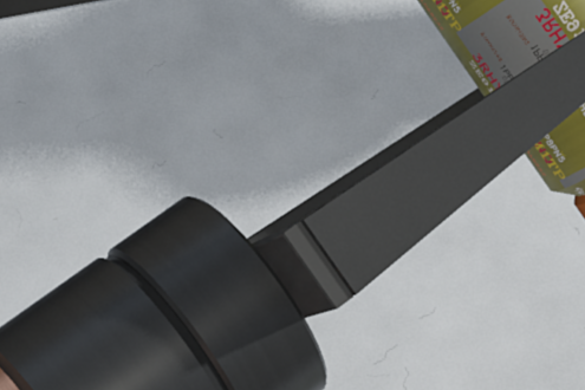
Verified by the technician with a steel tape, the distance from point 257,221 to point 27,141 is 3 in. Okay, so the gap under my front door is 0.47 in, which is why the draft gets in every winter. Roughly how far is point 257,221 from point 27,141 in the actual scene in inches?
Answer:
3 in
